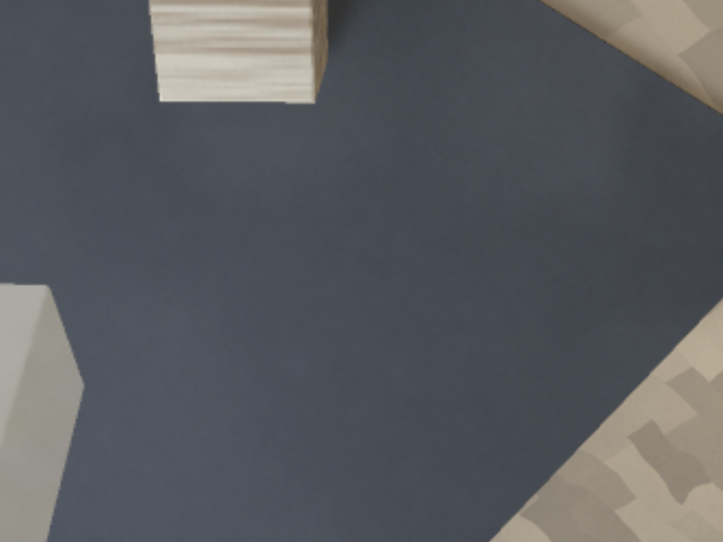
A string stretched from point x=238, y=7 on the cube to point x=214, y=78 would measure 14 mm.
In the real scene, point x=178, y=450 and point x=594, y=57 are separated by 144 mm, point to point.
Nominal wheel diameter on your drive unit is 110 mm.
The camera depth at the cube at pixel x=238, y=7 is 145 mm.
